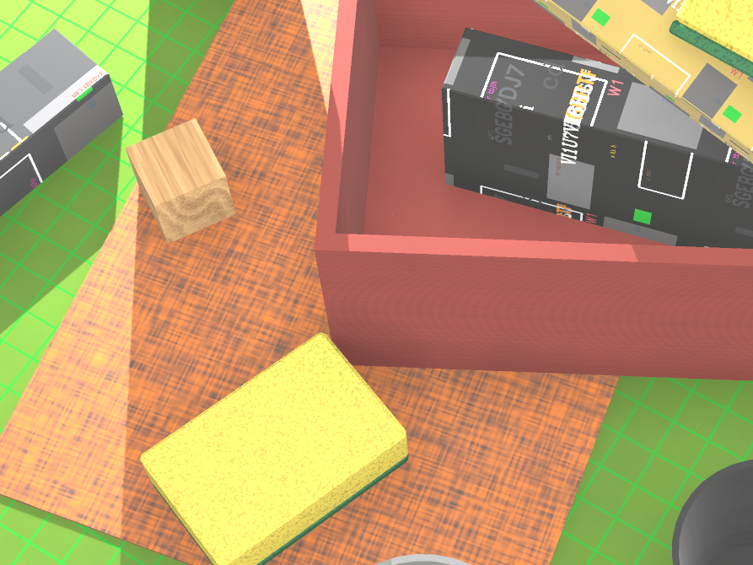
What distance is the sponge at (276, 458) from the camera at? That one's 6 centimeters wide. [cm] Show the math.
Physical size ≈ 6.0 cm, as given
Opposite edges: (231, 392), (324, 520)
Size in pixels = √((324 − 231)² + (520 − 392)²) = 158 px
Focal length ≈ 1680 px
Depth = focal length × physical size ÷ size in pixels = 1680 × 6.0 ÷ 158 = 63.8 cm
